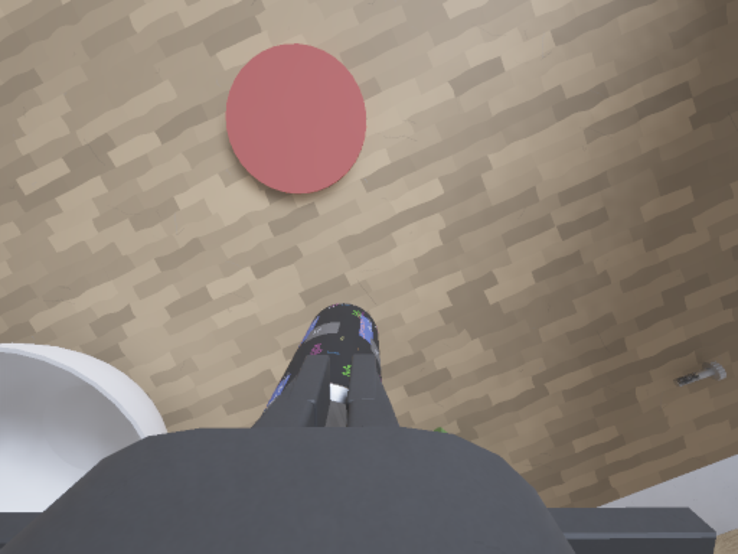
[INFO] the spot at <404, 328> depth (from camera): 10.4 inches
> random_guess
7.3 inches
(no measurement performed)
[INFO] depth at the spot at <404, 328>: 10.4 inches
